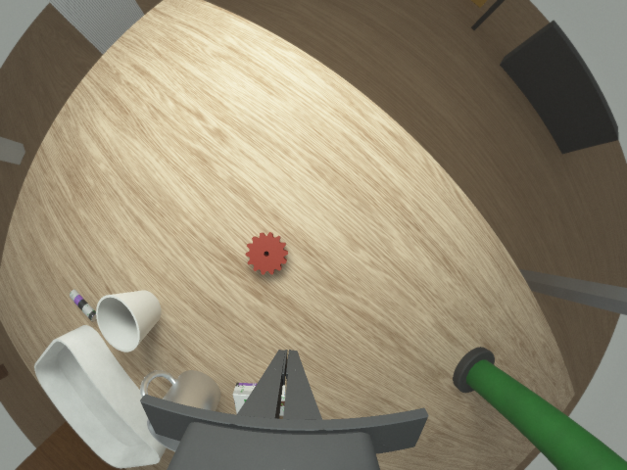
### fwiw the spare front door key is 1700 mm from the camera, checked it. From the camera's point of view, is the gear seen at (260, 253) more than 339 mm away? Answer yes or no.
no

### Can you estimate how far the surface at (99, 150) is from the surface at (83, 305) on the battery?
about 255 mm

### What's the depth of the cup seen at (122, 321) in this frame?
about 254 mm

